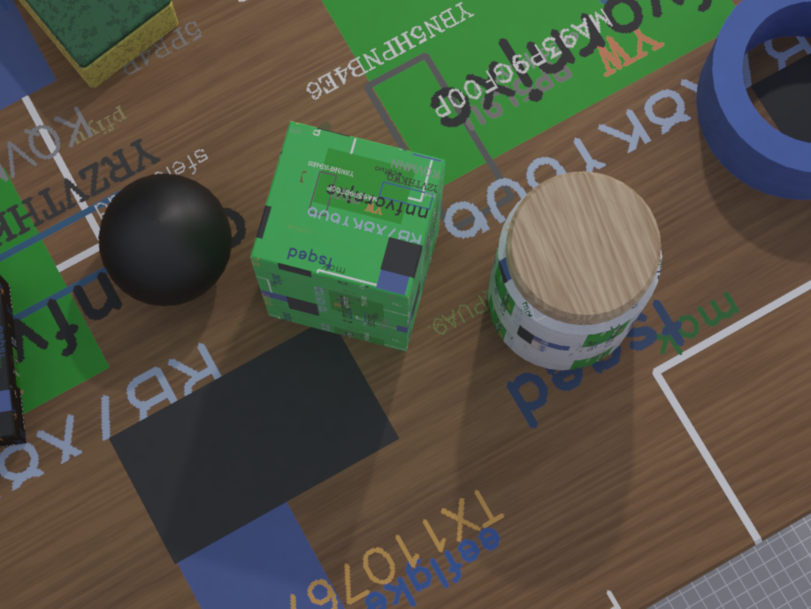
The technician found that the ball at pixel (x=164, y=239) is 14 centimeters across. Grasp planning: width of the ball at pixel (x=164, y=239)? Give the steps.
True size = 14.0 cm (as stated)
Answer: 14.0 cm
